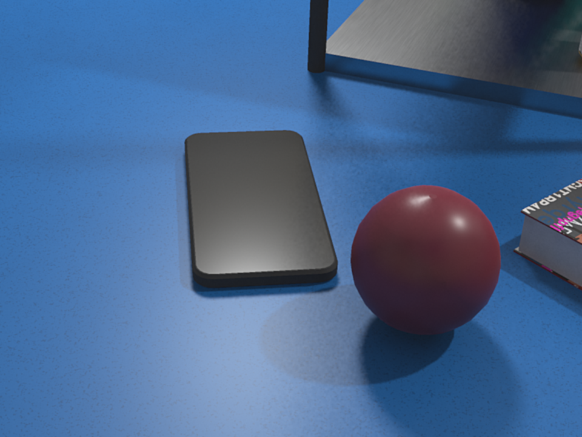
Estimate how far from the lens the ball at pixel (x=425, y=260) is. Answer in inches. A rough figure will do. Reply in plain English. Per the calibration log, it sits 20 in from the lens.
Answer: The depth is 20 in.
